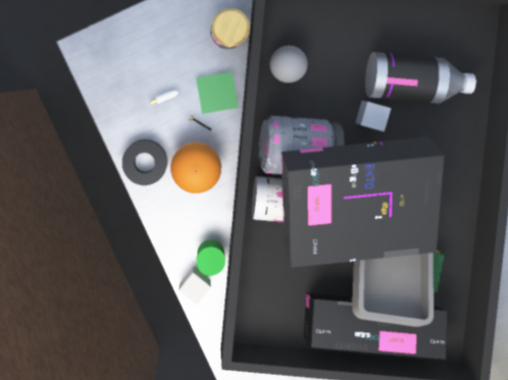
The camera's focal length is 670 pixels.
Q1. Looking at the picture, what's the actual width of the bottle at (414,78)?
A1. That'd be about 6.7 cm.

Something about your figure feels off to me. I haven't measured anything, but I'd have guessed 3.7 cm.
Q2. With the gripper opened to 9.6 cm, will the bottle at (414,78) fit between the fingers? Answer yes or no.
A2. yes

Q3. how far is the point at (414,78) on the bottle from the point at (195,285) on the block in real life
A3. Approximately 45.6 cm.

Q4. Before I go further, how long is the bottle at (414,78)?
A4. 16 cm or so.

